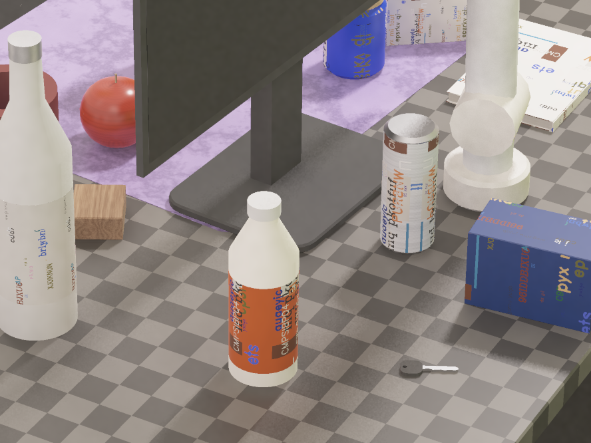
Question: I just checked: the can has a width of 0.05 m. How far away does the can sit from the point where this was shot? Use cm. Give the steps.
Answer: Actual size ~ 5.0 cm (as stated)
Edge pixels: (382, 182), (436, 185)
Size in the image = sqrt((436 - 382)**2 + (185 - 182)**2) = 54 px
Focal length ~ 2840 px
Depth = focal length * actual size / size in the image = 2840 * 5.0 / 54 = 263.0 cm
